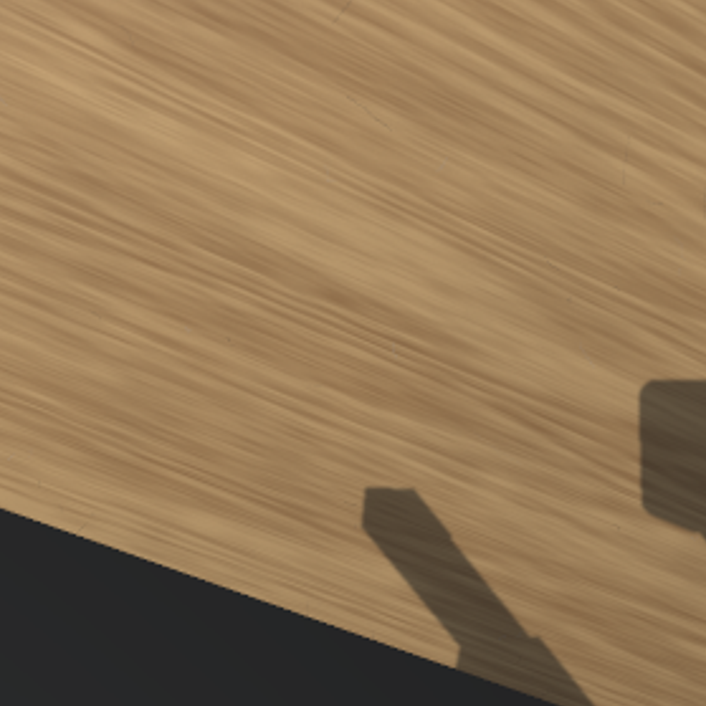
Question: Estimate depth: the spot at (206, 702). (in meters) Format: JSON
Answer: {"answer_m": 0.559}

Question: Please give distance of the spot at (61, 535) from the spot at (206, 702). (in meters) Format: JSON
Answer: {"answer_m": 0.152}

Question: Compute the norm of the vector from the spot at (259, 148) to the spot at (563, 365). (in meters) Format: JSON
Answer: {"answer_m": 0.116}

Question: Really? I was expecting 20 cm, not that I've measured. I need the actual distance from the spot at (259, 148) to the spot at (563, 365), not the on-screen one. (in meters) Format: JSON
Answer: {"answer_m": 0.116}

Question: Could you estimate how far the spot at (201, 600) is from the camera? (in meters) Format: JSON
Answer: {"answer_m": 0.624}

